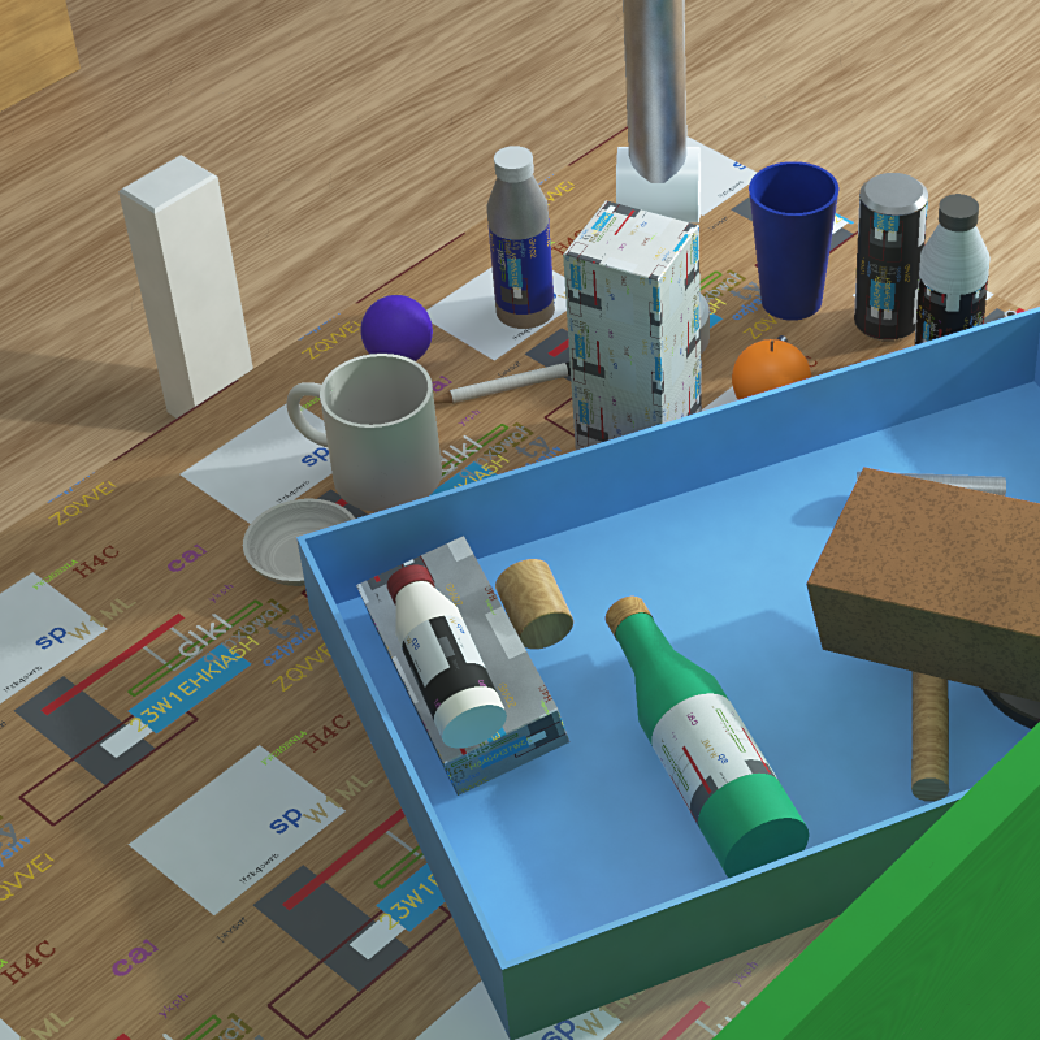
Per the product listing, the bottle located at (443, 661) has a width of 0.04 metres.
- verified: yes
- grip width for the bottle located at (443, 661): 0.04 metres
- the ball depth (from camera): 1.73 metres
